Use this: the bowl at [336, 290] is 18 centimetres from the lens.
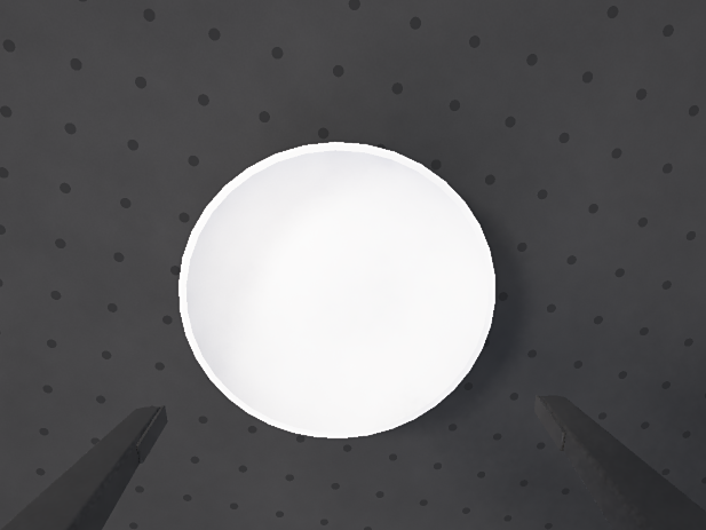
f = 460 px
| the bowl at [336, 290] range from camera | 18 centimetres |
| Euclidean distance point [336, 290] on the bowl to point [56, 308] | 11 centimetres |
